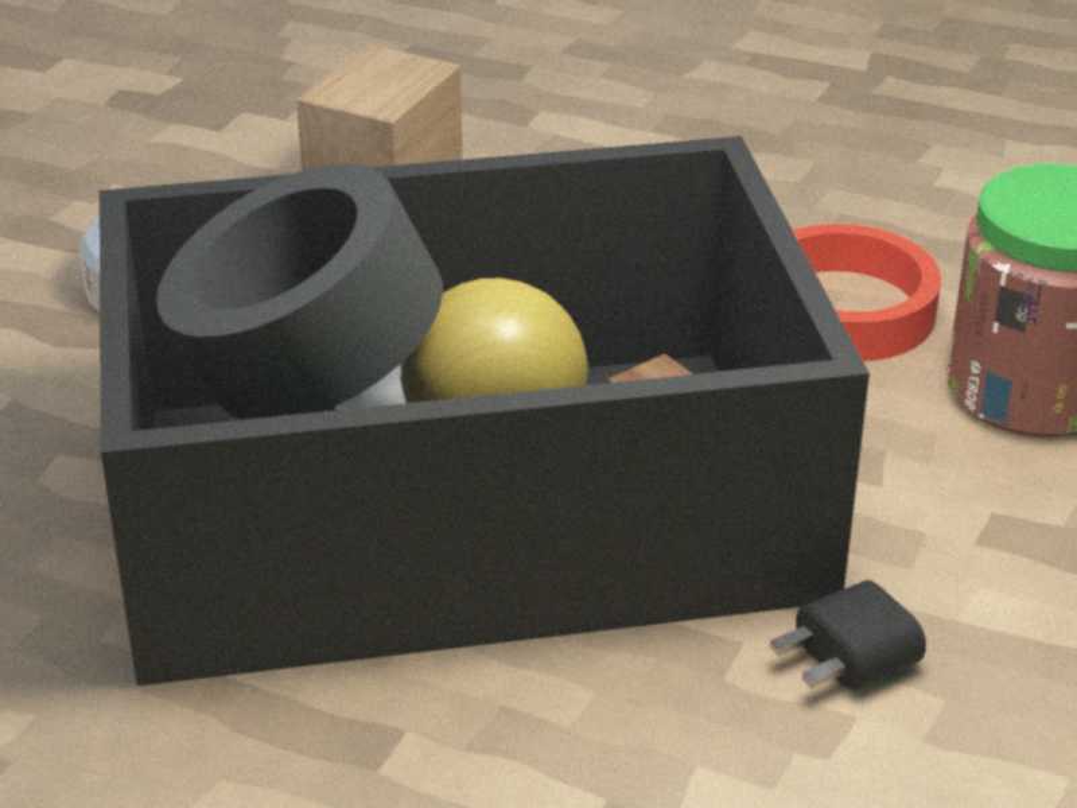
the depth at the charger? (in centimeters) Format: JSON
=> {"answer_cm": 82.6}
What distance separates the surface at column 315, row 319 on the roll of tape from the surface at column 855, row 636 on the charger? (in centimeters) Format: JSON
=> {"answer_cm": 25.2}
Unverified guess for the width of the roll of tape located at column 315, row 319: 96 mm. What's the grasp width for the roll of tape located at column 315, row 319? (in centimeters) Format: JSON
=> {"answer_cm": 10.5}
